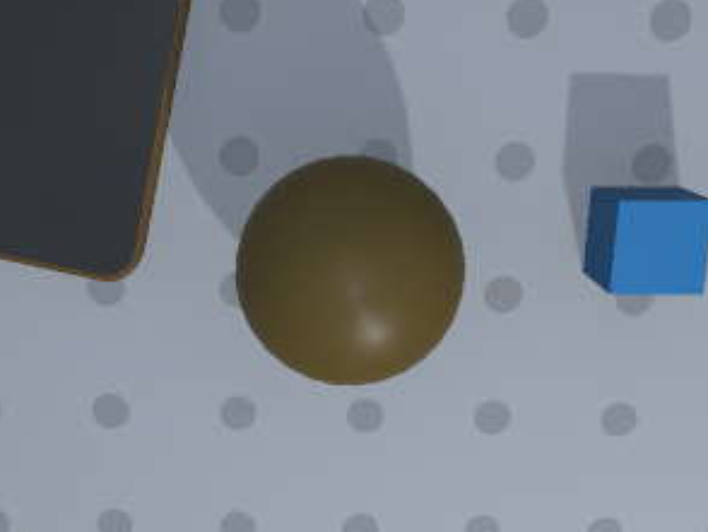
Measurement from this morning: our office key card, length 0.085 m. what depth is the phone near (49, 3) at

0.248 m

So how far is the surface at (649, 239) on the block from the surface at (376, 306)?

0.078 m

